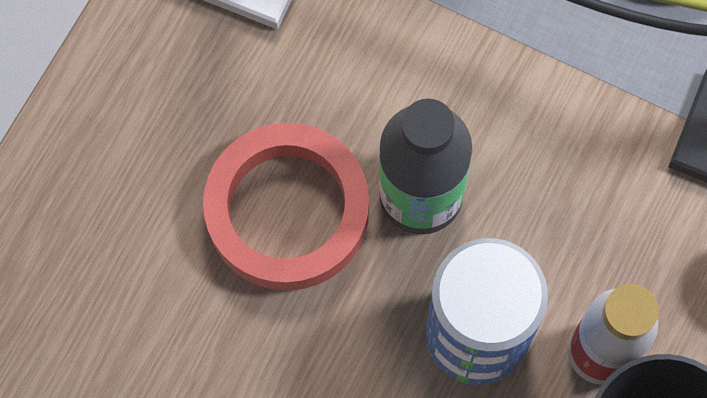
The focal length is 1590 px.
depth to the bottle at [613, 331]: 89.7 cm.
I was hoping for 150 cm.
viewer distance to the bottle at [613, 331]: 89.7 cm.
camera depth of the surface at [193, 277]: 103.1 cm.
